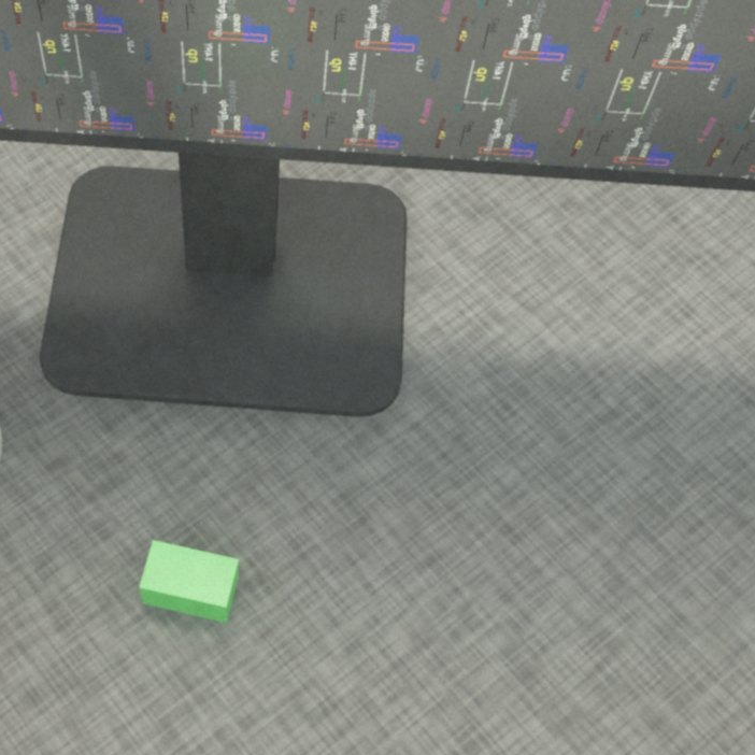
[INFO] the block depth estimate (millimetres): 687
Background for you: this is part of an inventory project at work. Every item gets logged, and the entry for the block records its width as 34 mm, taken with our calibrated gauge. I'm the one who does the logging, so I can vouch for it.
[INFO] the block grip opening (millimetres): 34
